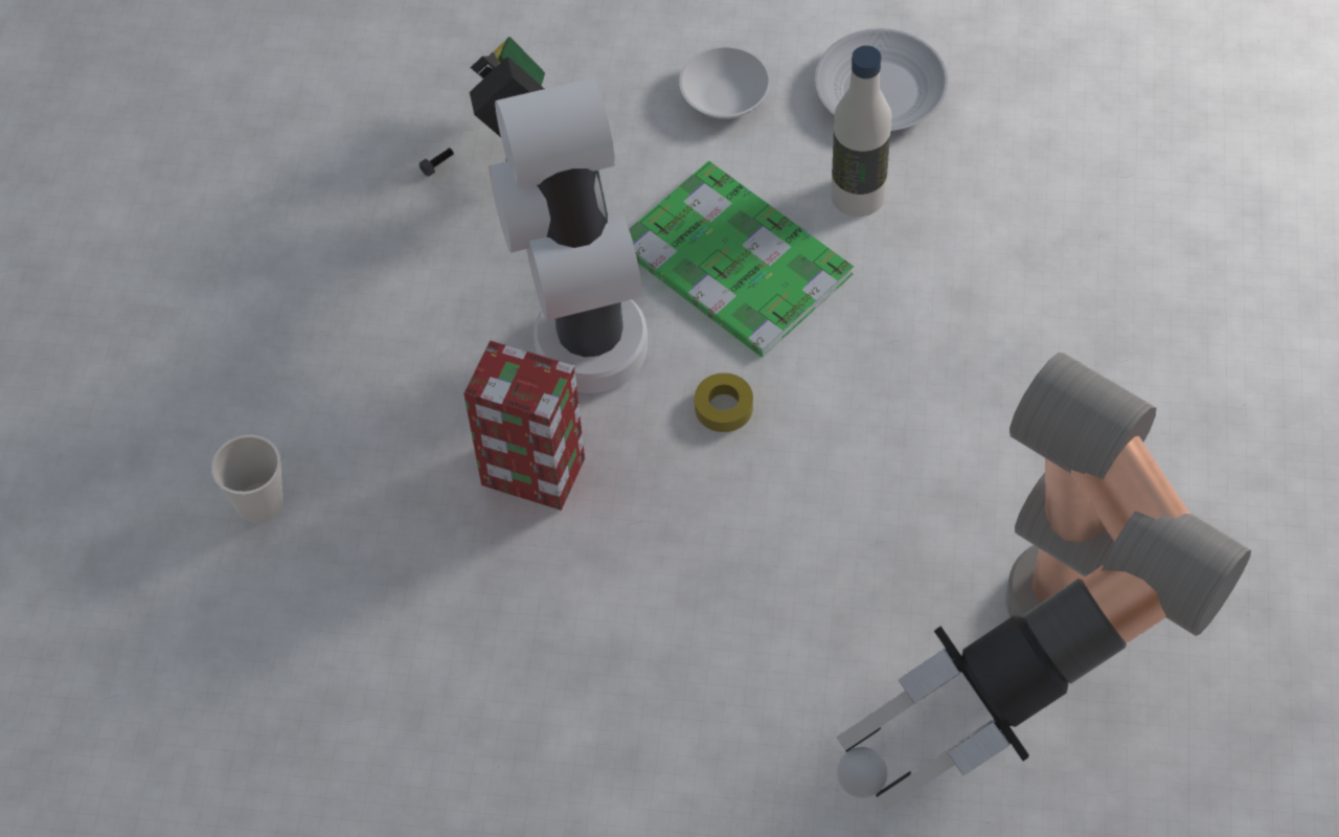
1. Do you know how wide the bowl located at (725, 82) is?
10 cm.
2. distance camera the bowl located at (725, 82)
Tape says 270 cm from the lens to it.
270 cm.
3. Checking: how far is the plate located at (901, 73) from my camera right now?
270 cm.
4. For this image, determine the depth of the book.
256 cm.
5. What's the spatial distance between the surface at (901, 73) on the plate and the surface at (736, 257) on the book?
32 cm.
